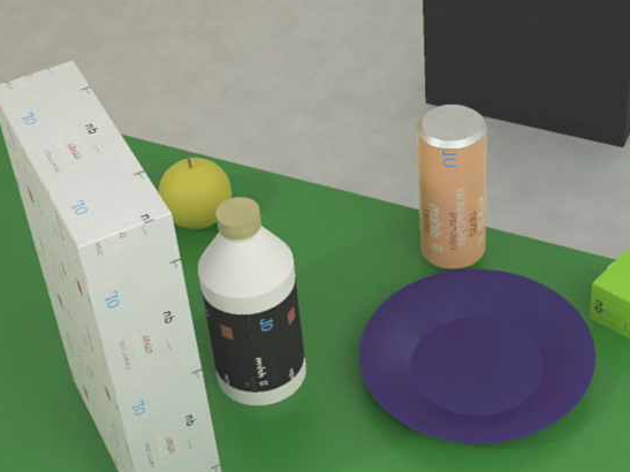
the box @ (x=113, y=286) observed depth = 81.1 cm.
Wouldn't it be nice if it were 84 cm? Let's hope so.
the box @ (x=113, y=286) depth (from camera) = 81.1 cm.
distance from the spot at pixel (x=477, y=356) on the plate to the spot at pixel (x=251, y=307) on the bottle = 19.2 cm.
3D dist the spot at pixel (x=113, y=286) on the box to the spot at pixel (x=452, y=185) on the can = 35.4 cm.
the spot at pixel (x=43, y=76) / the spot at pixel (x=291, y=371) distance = 29.3 cm.
